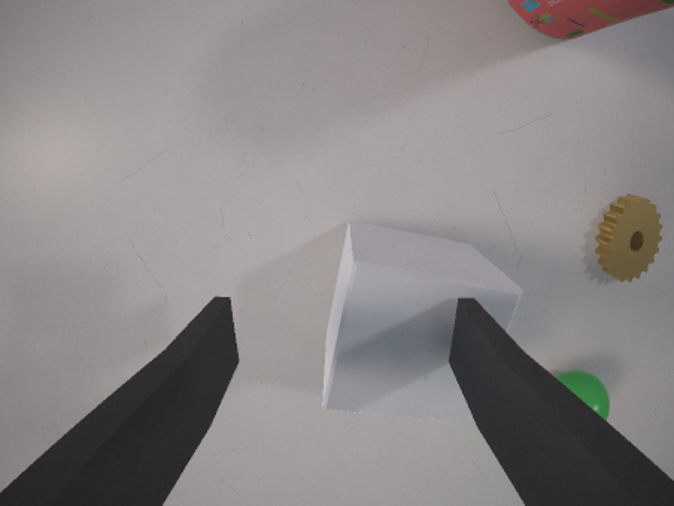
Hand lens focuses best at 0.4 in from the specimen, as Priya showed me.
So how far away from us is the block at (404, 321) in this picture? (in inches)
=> 3.9 in
